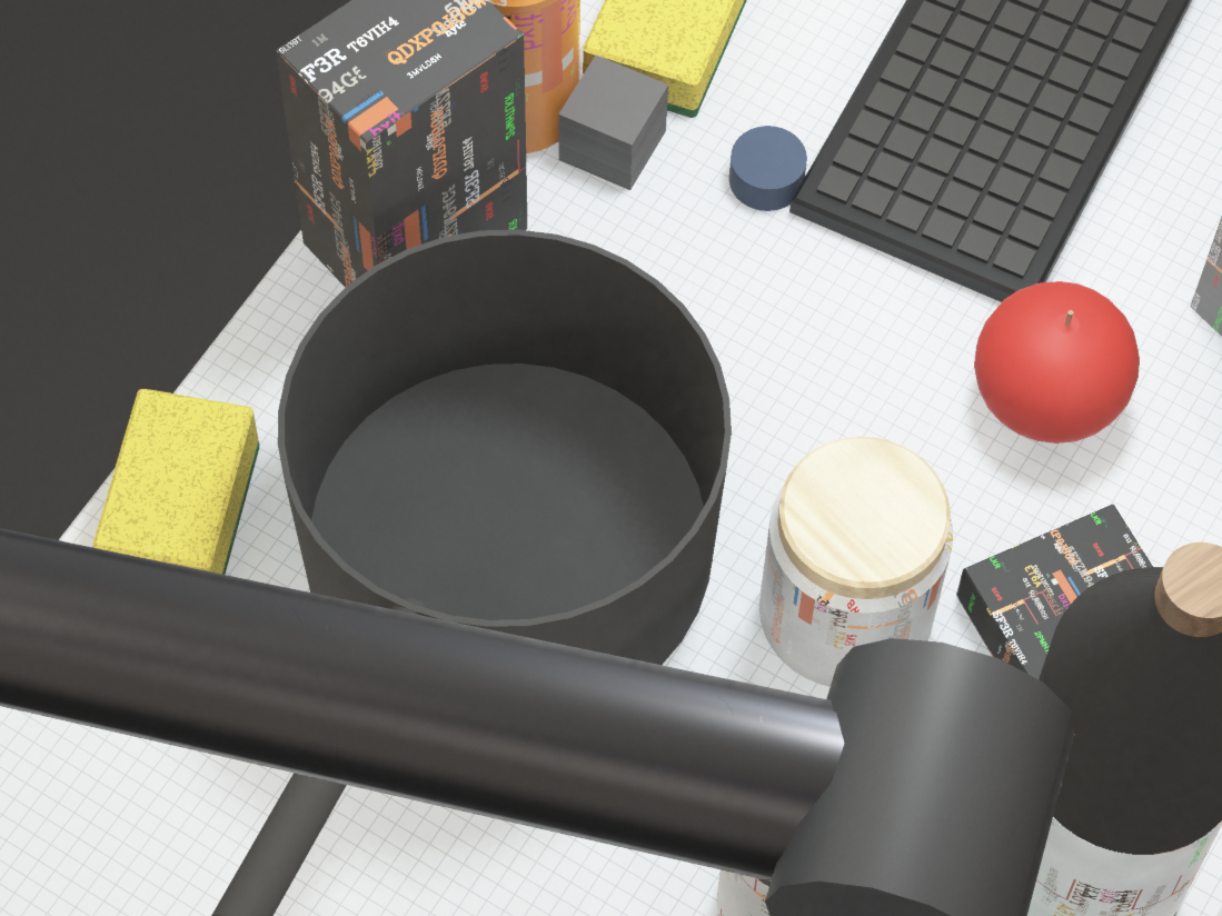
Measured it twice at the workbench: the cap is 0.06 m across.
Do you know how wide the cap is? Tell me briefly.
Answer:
Based on your figure, 0.06 m.
